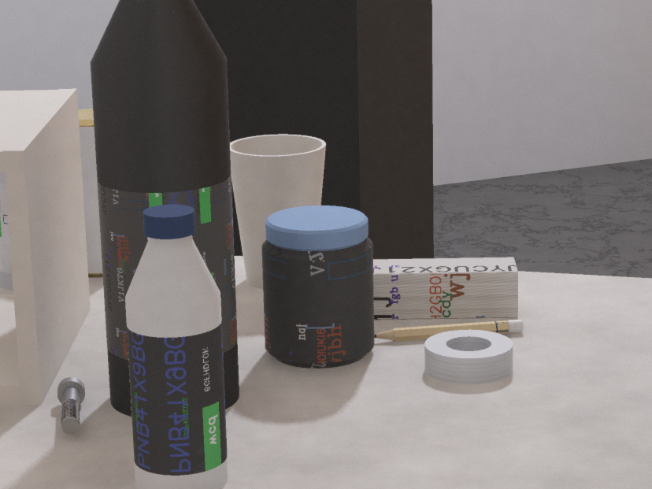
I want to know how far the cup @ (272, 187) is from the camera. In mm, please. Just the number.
1458
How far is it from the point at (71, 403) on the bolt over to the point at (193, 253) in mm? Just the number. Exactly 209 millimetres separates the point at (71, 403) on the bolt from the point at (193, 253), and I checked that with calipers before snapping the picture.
209
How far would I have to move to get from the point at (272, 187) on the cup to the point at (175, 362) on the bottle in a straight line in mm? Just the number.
447
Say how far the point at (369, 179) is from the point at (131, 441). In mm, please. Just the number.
1884
